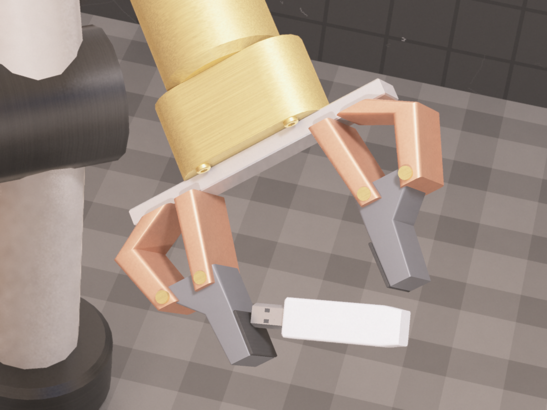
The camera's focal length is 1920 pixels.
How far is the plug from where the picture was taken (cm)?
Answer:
61.5
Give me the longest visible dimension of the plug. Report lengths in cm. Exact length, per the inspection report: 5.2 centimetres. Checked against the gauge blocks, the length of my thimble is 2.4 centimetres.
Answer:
5.2
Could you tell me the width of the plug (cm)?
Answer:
1.3
